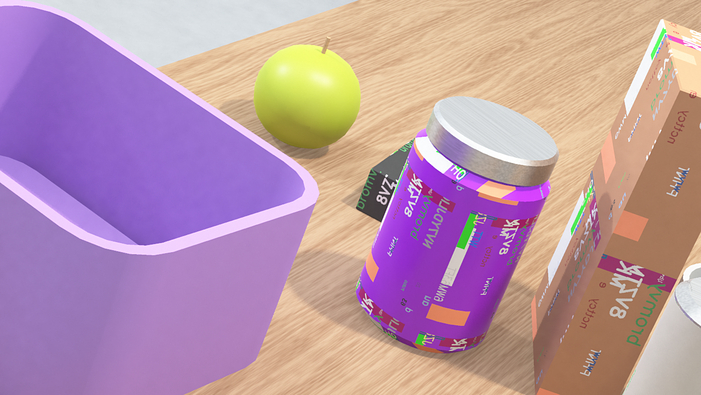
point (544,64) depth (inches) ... 50.5
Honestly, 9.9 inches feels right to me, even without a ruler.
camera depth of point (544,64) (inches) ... 50.5
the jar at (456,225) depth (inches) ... 31.8
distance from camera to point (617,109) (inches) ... 49.3
